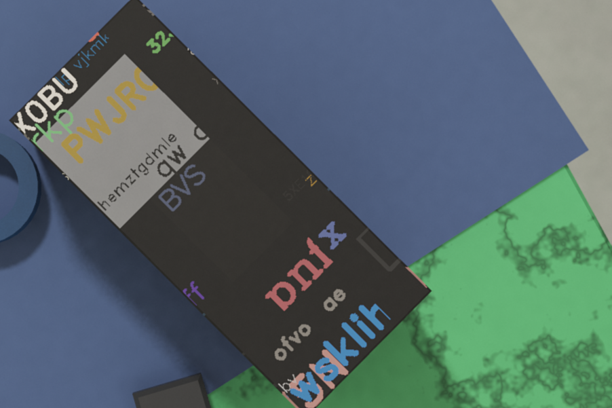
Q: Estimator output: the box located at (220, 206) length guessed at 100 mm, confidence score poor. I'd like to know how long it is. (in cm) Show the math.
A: Distance ≈ 63.7 cm
Edge pixels: (72, 57), (368, 354)
Apparent size = √((368 - 72)² + (354 - 57)²) = 419 px
Focal length ≈ 1710 px
Real size = distance × apparent size / focal length = 63.7 × 419 / 1710 = 15.6 cm
